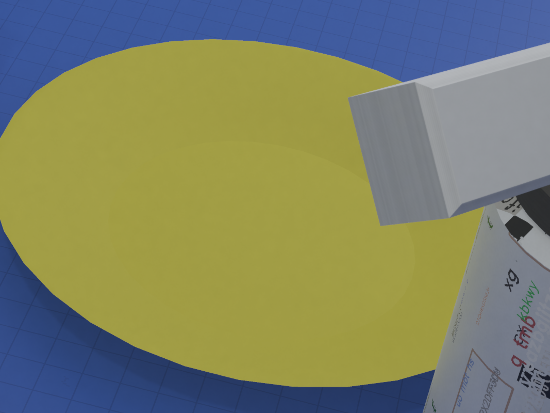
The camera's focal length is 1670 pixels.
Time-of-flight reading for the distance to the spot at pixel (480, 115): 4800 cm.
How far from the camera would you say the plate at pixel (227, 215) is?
Roughly 66 cm from the viewpoint.
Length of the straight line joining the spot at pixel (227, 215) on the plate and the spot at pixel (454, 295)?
approx 9.7 cm
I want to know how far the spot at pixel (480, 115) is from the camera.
That 4800 cm doesn't fit this picture. I'd estimate 30 cm.
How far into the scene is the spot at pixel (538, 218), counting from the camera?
About 47.2 cm.
